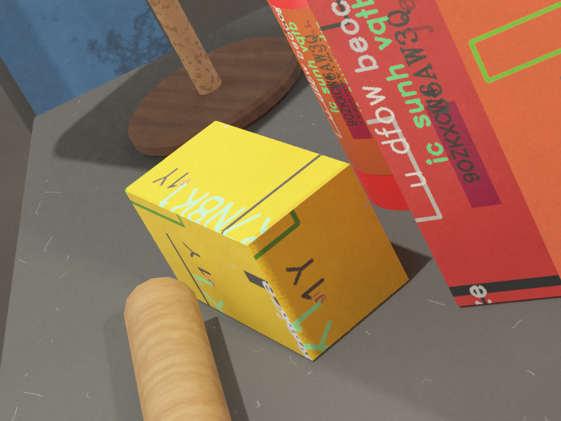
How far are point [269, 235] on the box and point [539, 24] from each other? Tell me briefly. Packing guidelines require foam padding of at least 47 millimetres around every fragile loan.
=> 171 millimetres
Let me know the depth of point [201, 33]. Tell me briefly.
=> Looks like 1981 millimetres.
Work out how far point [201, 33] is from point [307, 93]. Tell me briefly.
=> About 1377 millimetres, straight-line.
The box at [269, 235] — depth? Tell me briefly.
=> It's roughly 443 millimetres from the lens.
